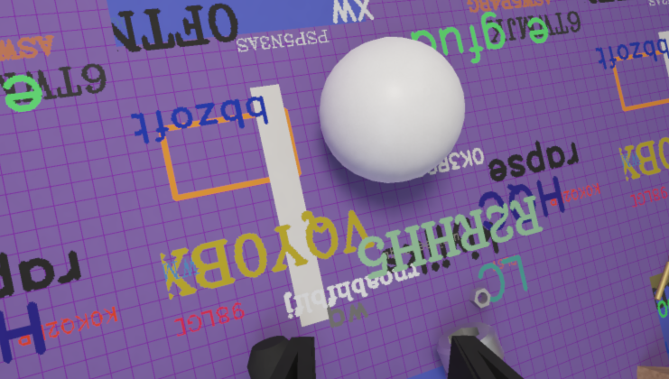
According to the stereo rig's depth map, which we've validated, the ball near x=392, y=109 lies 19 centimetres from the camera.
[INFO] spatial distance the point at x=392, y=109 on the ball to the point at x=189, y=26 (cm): 11
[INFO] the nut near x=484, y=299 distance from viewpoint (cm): 27
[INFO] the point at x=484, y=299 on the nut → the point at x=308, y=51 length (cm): 17
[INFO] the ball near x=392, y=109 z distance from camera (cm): 19
